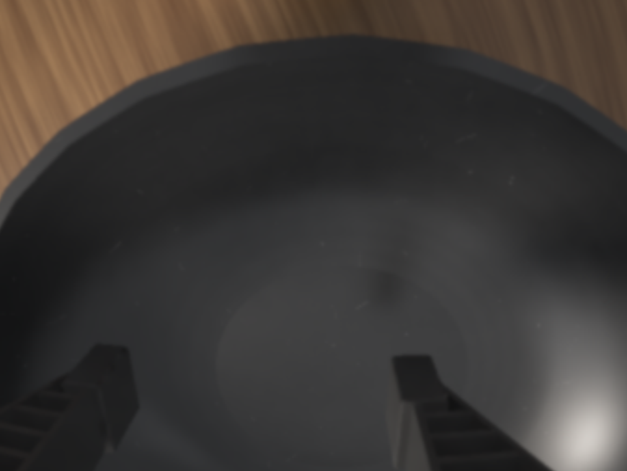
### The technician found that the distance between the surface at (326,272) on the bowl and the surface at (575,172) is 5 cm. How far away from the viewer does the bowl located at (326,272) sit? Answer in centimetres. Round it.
9 cm

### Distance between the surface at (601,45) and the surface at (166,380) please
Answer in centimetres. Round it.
12 cm

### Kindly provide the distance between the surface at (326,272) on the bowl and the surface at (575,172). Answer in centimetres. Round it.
5 cm

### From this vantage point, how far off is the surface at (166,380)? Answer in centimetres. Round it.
10 cm

